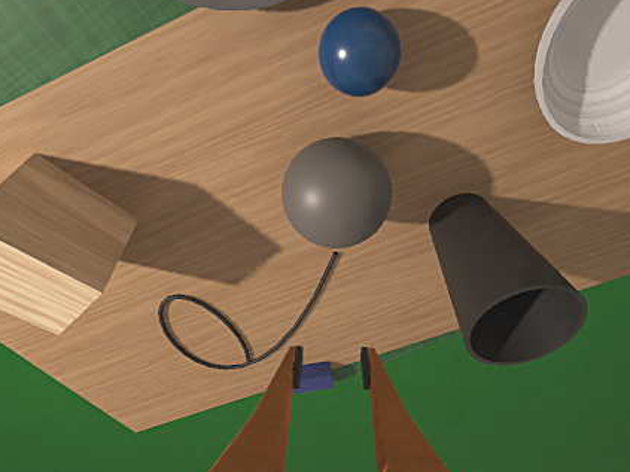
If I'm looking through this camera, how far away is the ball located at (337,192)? 8.4 inches.
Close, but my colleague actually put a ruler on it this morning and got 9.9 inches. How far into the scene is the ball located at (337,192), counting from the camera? 9.9 inches.
